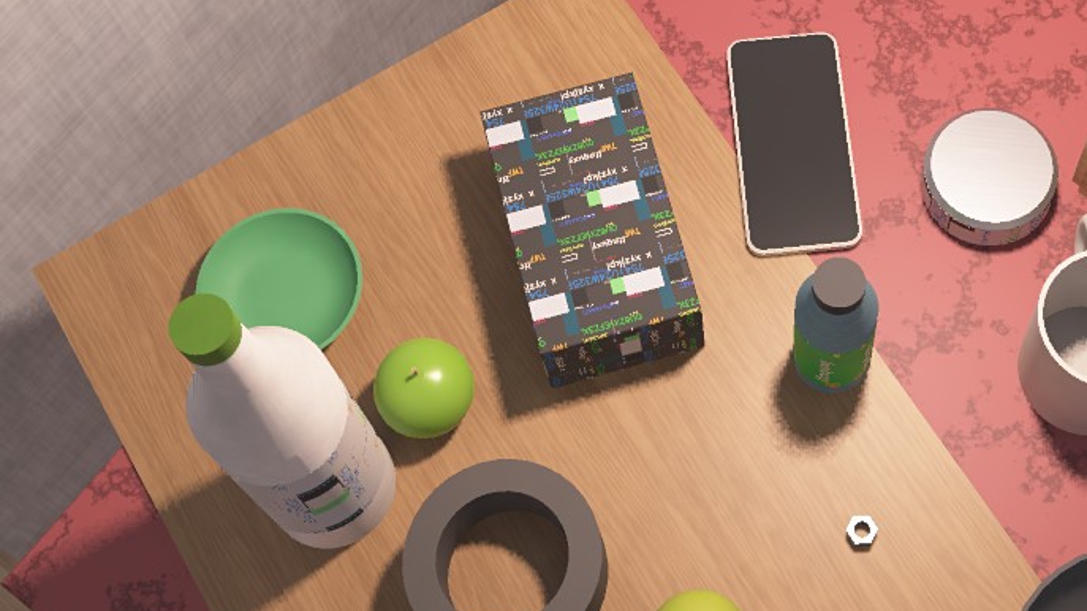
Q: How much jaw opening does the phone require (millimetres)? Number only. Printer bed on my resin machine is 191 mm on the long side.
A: 72
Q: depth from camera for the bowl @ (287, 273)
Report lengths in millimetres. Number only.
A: 1214
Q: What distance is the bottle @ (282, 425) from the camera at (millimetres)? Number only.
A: 962
